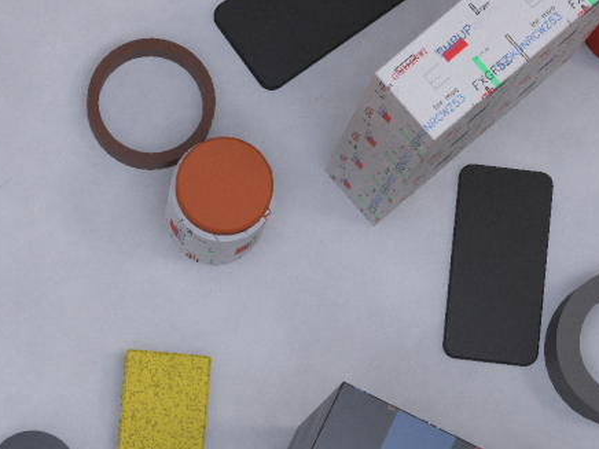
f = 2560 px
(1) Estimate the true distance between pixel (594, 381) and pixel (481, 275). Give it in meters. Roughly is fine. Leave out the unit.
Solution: 0.1
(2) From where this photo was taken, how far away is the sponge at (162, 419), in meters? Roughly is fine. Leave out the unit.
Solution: 1.8
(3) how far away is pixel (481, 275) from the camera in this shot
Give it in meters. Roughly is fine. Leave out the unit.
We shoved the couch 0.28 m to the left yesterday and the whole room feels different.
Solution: 1.8
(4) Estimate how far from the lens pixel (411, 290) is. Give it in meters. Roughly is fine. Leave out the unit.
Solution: 1.8
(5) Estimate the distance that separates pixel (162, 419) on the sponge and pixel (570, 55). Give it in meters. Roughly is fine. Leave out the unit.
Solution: 0.4
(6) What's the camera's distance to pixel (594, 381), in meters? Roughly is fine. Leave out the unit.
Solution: 1.8
